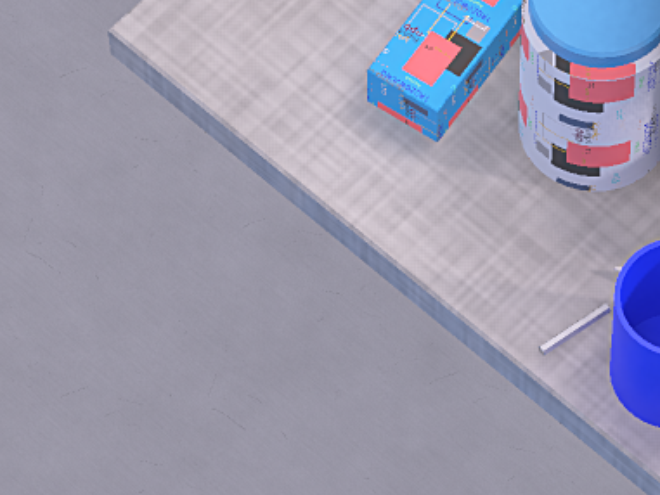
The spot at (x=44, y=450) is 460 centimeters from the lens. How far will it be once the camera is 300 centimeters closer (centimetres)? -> 160 centimeters
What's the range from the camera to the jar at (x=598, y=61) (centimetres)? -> 333 centimeters
